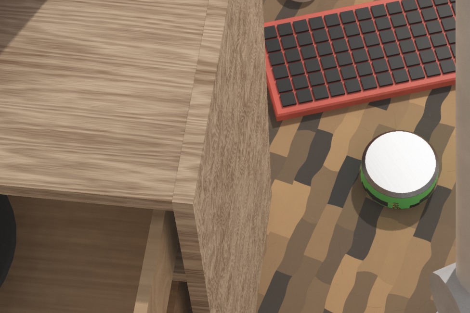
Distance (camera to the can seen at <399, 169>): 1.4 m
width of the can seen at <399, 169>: 0.08 m
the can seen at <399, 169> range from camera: 1.4 m
